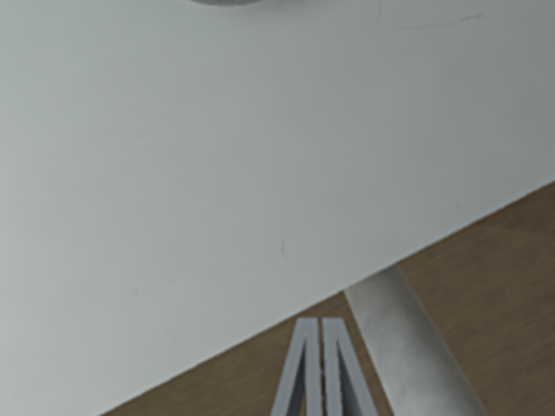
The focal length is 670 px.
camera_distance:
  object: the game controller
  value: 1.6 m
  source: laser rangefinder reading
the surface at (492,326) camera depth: 1.56 m.
